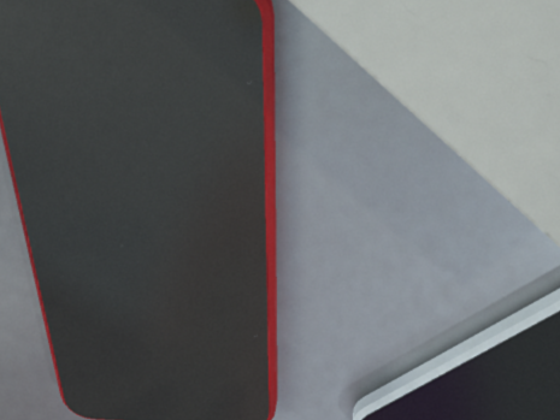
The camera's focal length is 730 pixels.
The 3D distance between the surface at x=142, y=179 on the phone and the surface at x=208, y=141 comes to 0.9 inches.
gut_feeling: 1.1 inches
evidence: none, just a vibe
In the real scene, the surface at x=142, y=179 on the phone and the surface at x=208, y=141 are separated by 0.9 inches, point to point.
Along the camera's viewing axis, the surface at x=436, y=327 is 8.8 inches out.
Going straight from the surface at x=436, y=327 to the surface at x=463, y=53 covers 4.6 inches.
